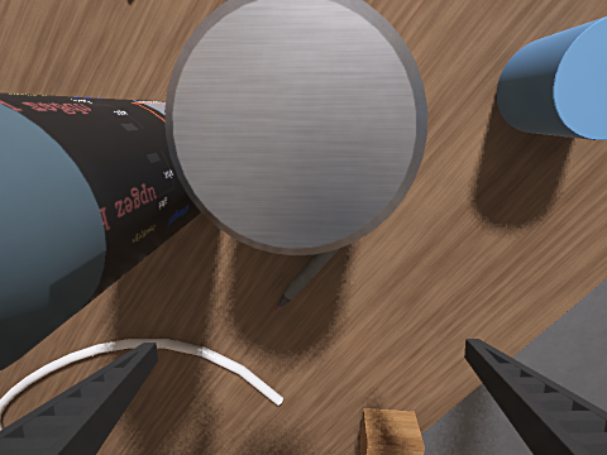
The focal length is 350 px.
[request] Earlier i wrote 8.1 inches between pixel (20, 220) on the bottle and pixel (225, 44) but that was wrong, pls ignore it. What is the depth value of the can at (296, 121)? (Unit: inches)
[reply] about 3.7 inches
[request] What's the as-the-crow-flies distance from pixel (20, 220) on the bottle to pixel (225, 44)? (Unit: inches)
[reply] about 2.4 inches
